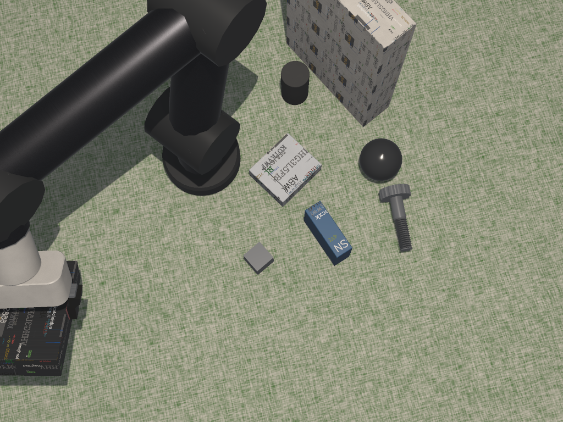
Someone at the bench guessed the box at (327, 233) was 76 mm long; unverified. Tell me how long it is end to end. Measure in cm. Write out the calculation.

Depth ≈ 117.8 cm
Edges: (309, 207), (344, 259)
Span in pixels = √((344 - 309)² + (259 - 207)²) = 63 px
Focal length ≈ 790 px
True span = depth × span in pixels / focal length = 117.8 × 63 / 790 = 9.4 cm
